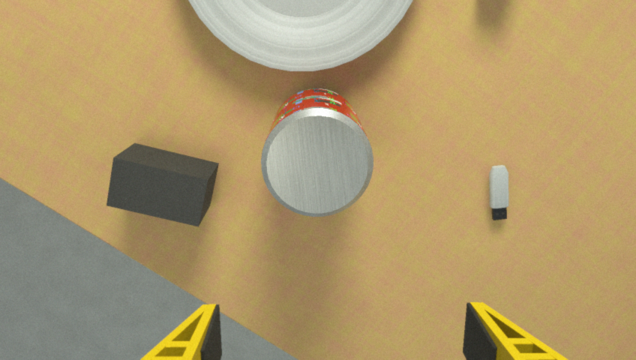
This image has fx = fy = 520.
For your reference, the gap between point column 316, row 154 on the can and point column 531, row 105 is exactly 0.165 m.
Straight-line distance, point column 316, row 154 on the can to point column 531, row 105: 0.165 m.
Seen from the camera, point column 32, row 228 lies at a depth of 0.986 m.
